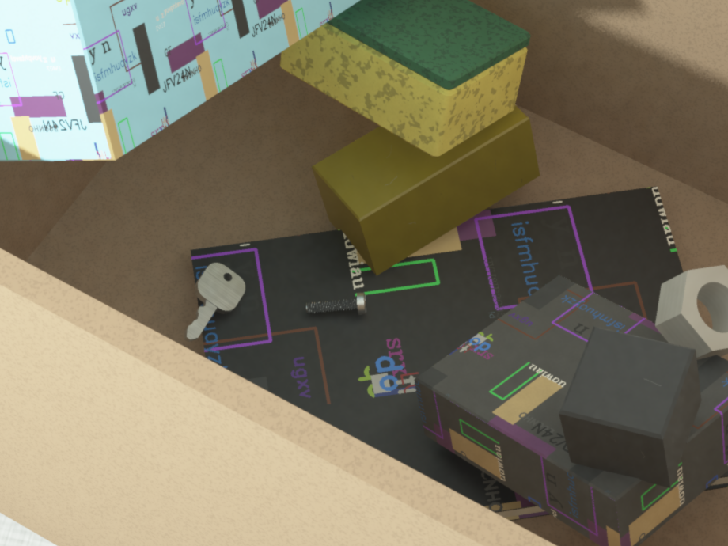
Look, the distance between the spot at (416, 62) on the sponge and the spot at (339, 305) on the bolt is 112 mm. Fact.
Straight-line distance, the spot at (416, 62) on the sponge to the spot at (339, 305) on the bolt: 112 mm.
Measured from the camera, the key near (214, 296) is 742 mm away.
